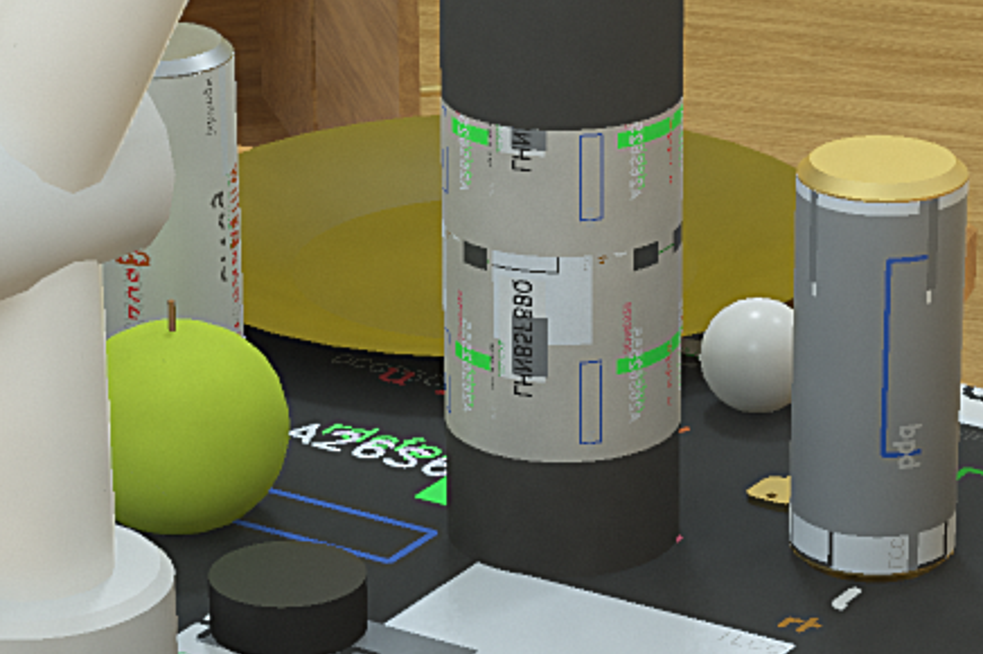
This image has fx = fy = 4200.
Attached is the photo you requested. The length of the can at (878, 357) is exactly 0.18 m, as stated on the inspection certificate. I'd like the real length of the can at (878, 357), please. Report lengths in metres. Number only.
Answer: 0.18
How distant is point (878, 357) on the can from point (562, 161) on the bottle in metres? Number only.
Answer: 0.15
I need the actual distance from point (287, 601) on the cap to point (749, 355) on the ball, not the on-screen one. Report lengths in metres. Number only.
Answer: 0.3
